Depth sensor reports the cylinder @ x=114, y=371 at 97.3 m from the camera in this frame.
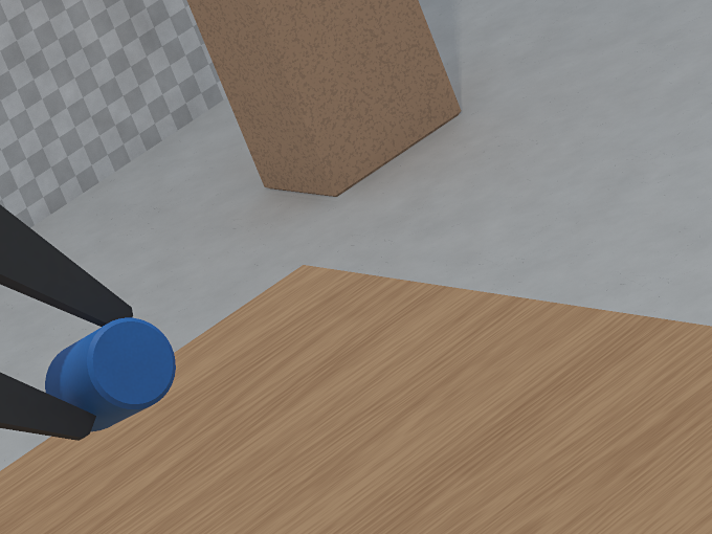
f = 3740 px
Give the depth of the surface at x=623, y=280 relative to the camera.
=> About 358.7 cm
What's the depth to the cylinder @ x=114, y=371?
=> 97.3 m can't be right. It looks like about 97.3 cm.
